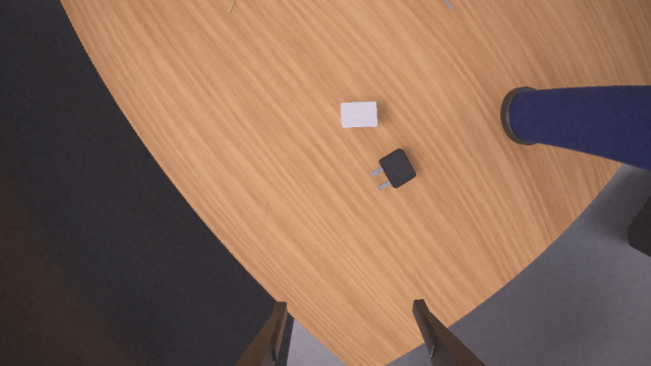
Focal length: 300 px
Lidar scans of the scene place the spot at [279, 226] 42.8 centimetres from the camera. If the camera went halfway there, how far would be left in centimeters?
21.4 centimetres.
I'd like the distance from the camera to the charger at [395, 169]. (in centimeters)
38.7 centimetres.
